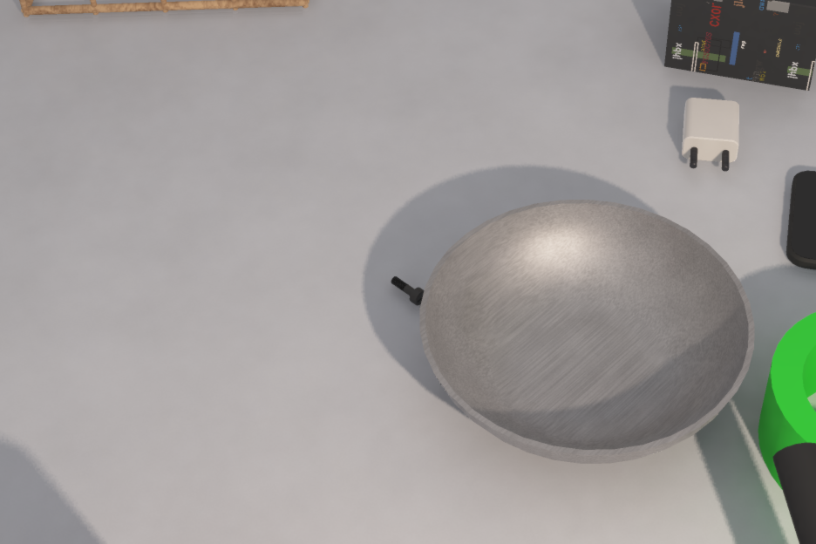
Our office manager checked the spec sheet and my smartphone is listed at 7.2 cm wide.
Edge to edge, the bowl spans 16.9 cm.
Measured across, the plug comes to 3.3 cm.
